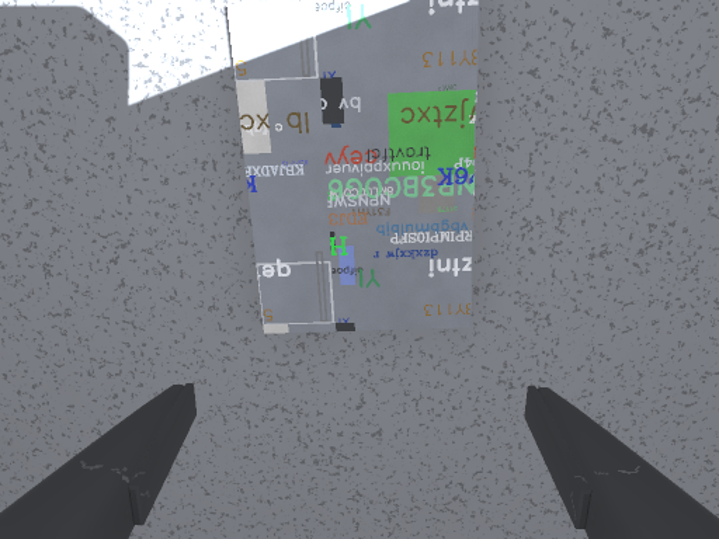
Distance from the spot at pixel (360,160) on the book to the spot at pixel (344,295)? 3.2in
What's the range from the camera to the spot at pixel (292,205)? 13.3in
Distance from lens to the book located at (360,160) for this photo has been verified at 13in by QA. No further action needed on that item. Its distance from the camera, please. 13in
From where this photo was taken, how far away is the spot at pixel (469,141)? 12.8in
